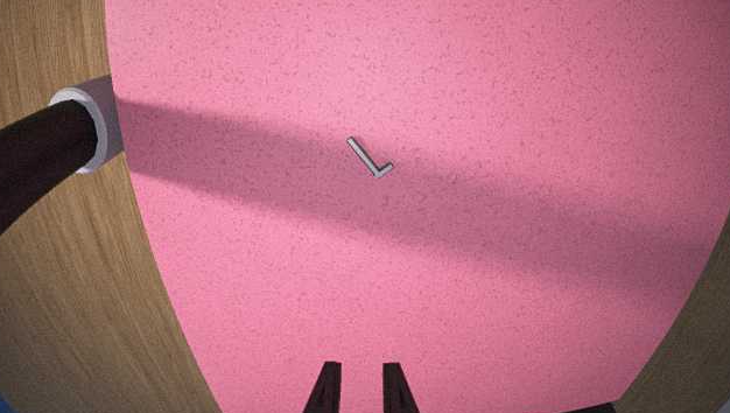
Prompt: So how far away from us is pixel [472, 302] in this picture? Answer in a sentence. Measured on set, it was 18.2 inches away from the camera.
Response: The camera is separated from pixel [472, 302] by 18.2 inches.

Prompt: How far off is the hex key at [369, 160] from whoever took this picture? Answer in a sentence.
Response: The hex key at [369, 160] has a depth from the camera of 14.2 inches.

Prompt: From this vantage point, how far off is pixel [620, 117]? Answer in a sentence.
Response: Along the camera's viewing axis, pixel [620, 117] is 13.3 inches out.

